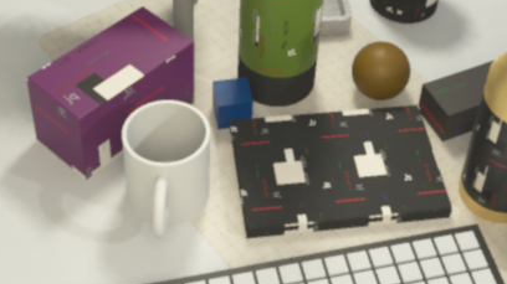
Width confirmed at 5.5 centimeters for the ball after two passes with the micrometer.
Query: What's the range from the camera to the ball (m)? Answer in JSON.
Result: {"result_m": 0.945}
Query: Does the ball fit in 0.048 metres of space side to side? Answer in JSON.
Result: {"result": false}
